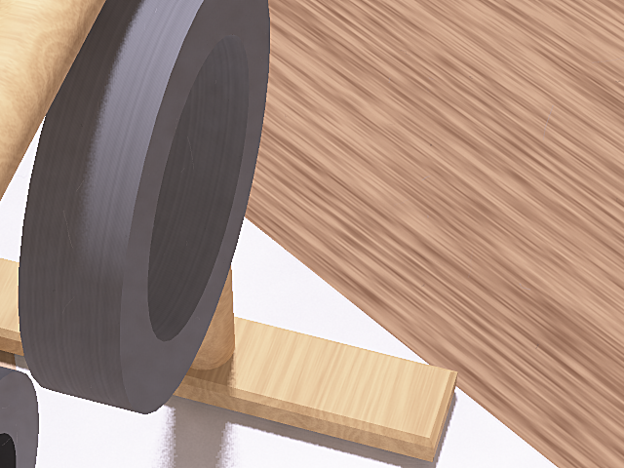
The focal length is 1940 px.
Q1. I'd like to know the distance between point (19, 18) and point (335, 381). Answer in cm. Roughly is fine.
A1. 25 cm

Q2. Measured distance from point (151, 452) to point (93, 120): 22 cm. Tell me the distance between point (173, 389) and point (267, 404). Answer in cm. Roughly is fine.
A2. 13 cm

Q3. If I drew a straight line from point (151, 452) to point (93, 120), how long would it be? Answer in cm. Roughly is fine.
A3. 22 cm

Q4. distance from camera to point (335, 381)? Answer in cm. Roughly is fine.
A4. 63 cm

